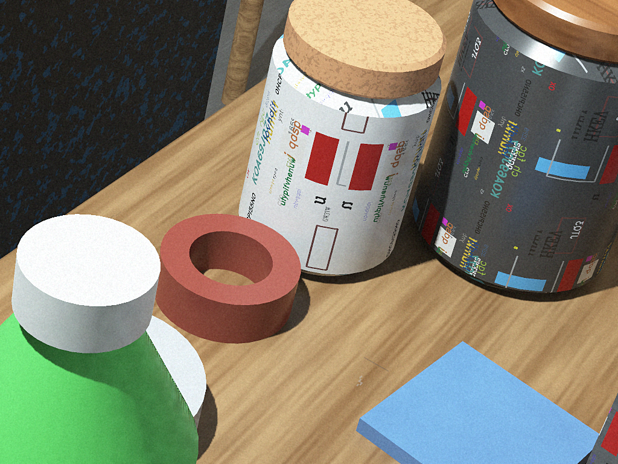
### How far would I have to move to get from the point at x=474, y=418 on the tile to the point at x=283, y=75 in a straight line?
approx. 14.3 centimeters

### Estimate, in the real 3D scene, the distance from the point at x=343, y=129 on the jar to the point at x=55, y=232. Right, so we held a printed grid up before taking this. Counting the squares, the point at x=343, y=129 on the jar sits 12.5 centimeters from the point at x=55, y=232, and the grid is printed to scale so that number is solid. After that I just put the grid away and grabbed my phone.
12.5 centimeters

